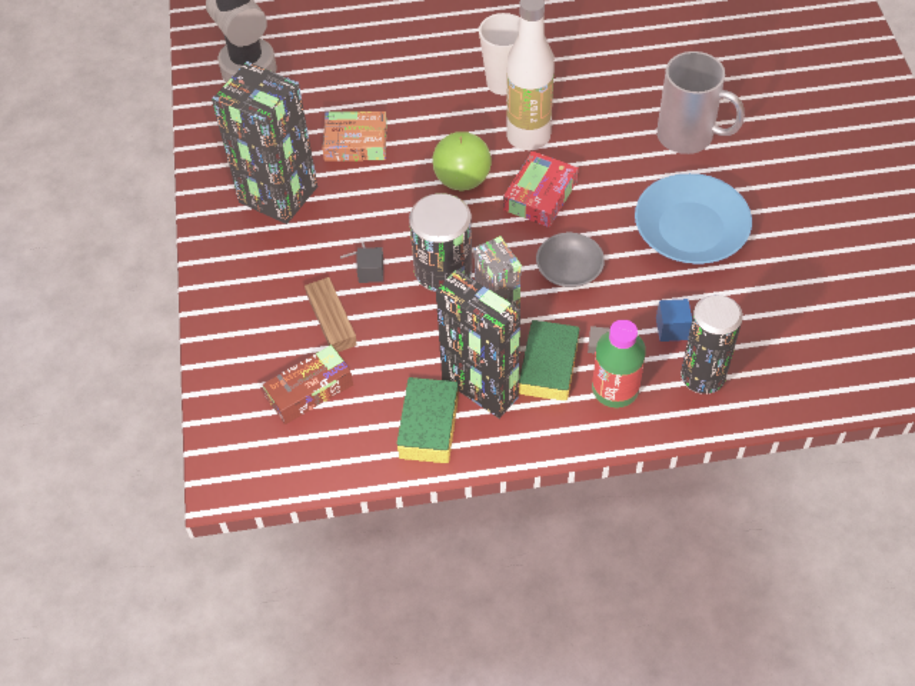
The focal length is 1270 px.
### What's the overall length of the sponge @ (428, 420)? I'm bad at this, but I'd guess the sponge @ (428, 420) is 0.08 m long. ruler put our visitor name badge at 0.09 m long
0.09 m

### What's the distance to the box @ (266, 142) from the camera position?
1.52 m

